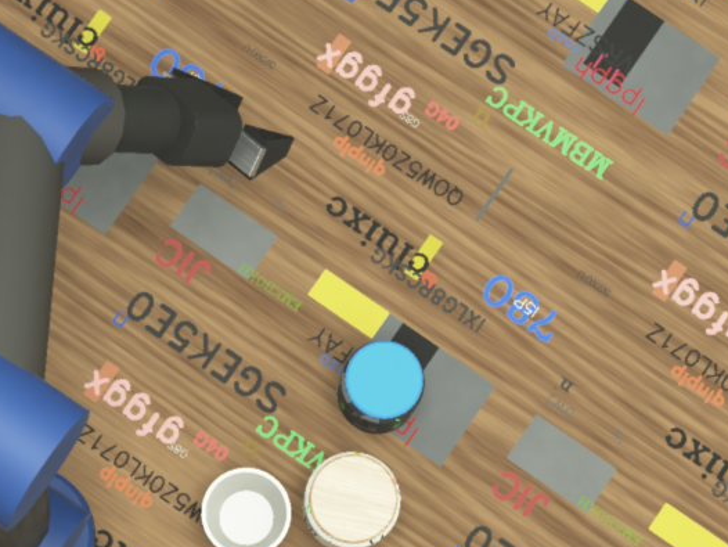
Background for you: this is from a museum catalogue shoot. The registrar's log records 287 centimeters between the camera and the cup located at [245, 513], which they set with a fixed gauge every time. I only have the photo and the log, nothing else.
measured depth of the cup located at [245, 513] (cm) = 287
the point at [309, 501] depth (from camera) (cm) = 274
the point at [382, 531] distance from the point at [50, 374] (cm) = 46
